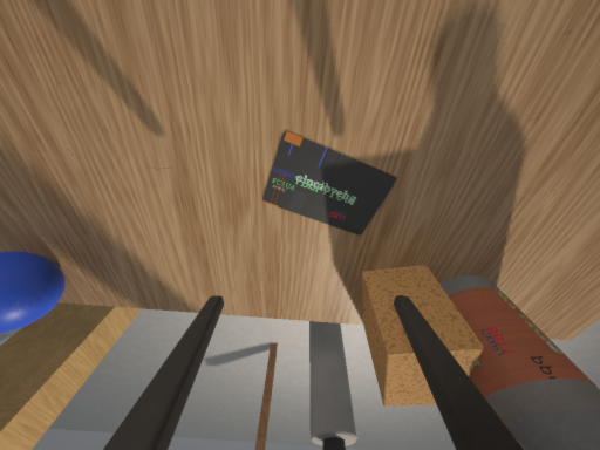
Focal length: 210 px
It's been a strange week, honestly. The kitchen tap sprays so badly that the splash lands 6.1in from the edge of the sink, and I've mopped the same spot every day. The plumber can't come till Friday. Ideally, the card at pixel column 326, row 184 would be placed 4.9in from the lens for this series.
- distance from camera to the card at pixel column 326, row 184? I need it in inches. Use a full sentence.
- The depth at the card at pixel column 326, row 184 is 6in.
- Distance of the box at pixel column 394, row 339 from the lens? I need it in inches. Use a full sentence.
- Relative to the camera, the box at pixel column 394, row 339 sits at a depth of 5.5in.
